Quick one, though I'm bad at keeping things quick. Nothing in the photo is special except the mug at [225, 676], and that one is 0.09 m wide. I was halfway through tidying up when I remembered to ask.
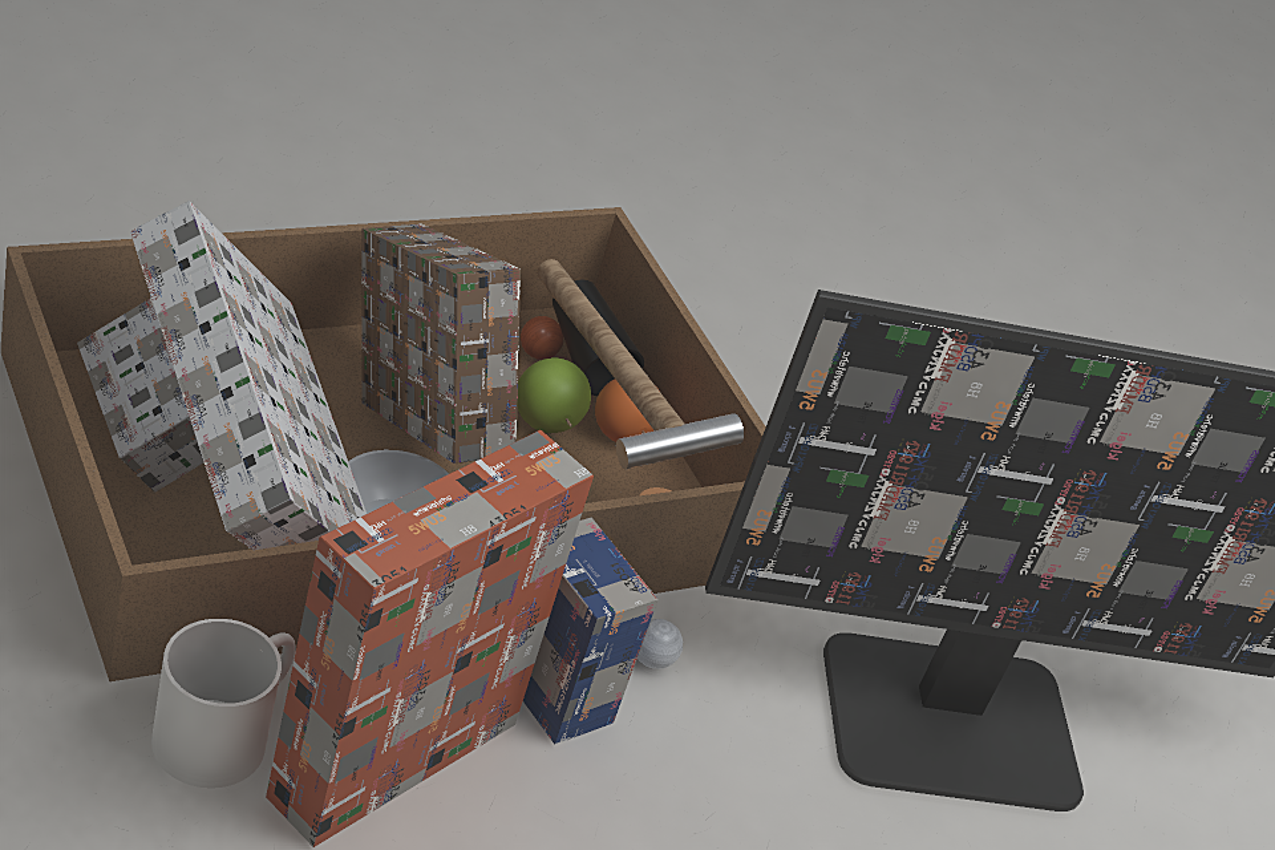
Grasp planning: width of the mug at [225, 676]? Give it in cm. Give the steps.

Actual size: about 9.0 cm (given)
Answer: 9.0 cm
